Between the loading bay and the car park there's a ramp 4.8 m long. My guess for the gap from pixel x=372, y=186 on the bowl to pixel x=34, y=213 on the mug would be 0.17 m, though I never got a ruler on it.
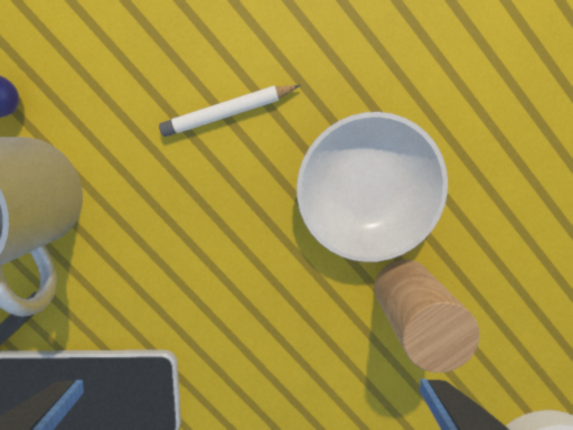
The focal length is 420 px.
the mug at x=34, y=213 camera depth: 0.24 m
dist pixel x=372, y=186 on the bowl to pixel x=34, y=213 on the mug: 0.21 m
